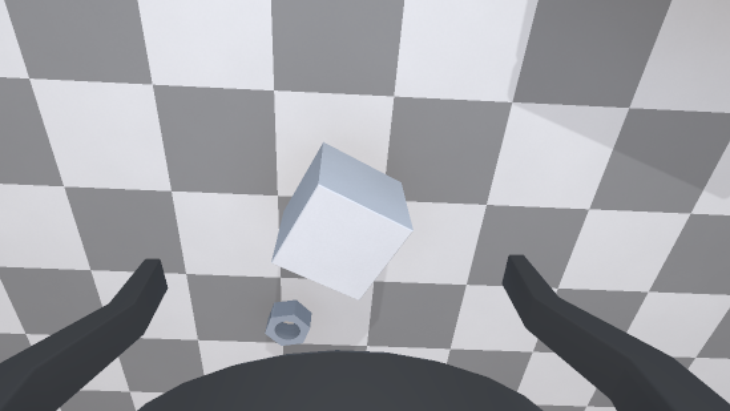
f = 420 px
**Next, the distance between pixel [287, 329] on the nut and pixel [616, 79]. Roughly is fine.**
About 18 centimeters

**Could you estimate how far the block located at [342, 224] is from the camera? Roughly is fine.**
About 14 centimeters

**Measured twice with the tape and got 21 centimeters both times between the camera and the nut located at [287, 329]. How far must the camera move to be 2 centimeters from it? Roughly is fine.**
19 centimeters

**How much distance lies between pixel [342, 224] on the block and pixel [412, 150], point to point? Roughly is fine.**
About 5 centimeters

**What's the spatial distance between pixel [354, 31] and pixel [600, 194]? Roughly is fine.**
About 12 centimeters

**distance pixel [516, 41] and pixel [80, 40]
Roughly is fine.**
About 15 centimeters

